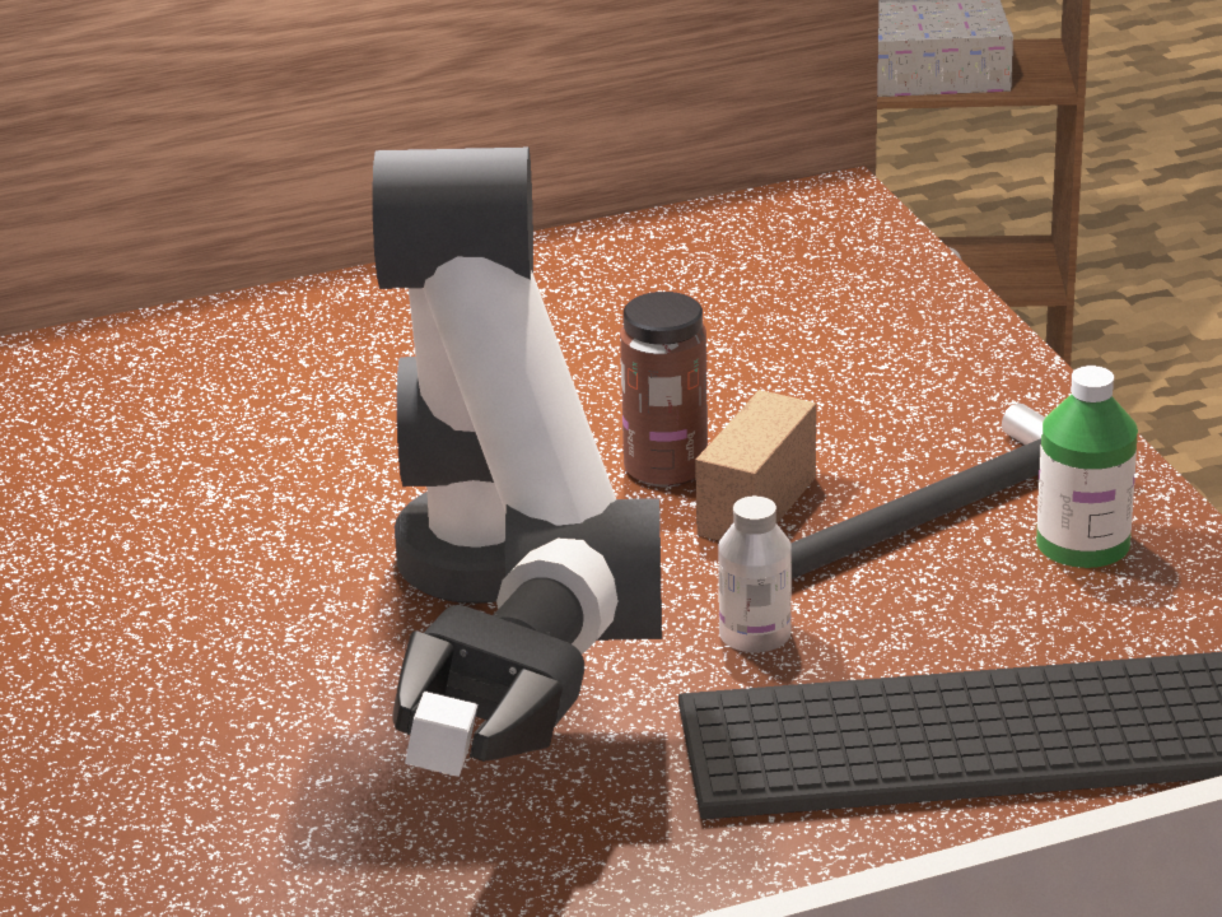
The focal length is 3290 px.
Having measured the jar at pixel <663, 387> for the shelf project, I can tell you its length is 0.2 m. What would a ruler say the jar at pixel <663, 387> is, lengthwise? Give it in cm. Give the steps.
Real size = 20.0 cm (as stated)
No estimate is needed, so the answer is 20.0 cm.
